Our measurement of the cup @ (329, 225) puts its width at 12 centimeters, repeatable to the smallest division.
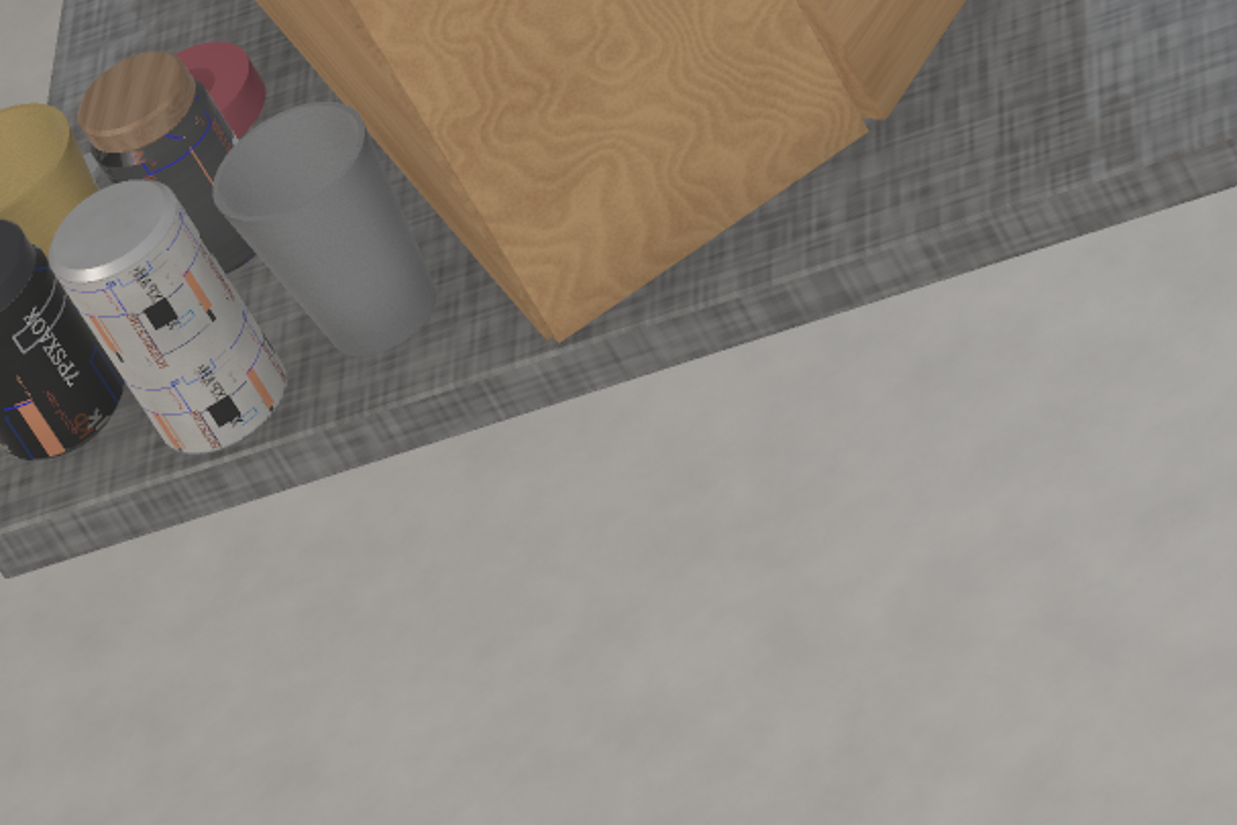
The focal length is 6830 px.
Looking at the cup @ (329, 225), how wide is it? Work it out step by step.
Real size = 12.0 cm, as given
So the width is 12.0 cm.
